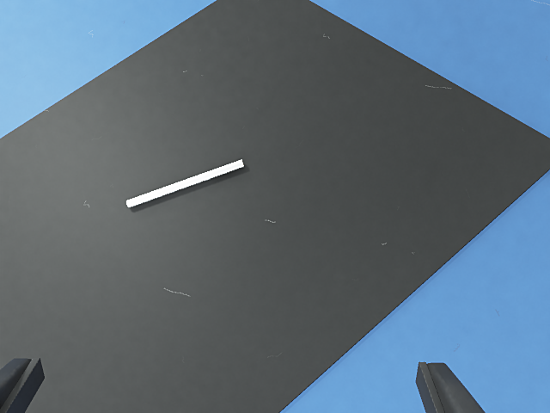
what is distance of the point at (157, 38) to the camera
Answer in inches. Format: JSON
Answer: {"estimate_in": 12.8}
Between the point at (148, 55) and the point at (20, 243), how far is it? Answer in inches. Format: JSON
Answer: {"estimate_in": 5.5}
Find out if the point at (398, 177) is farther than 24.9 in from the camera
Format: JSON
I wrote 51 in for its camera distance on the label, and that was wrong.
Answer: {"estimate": false}
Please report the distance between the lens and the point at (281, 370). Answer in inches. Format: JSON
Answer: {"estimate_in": 7.6}
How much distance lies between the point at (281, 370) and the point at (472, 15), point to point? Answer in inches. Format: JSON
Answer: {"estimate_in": 8.6}
